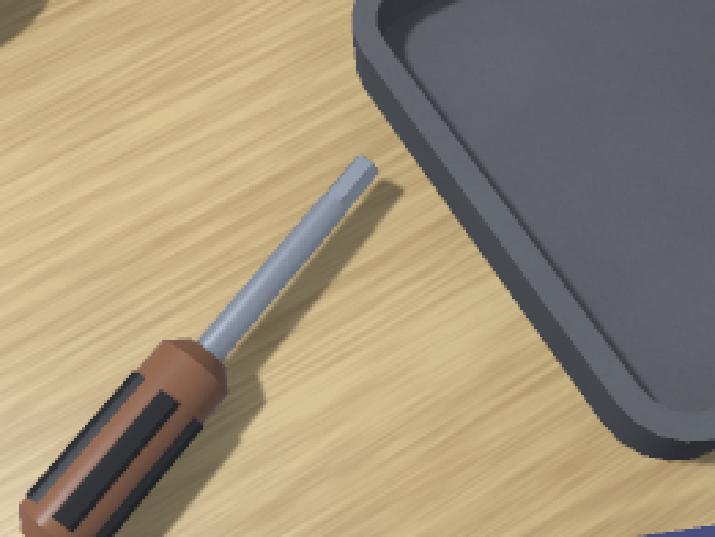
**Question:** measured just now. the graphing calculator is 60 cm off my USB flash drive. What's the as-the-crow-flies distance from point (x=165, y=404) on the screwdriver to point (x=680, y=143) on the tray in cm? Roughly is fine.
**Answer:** 11 cm

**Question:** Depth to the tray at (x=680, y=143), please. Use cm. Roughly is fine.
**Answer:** Roughly 19 cm.

